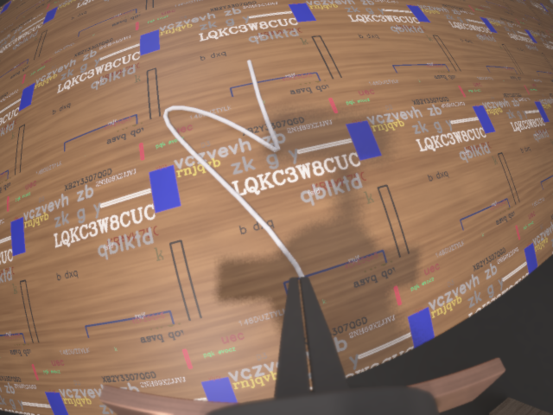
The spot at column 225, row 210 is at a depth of 190 millimeters.
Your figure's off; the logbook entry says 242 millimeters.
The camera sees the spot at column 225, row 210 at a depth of 242 millimeters.
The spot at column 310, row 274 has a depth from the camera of 235 millimeters.
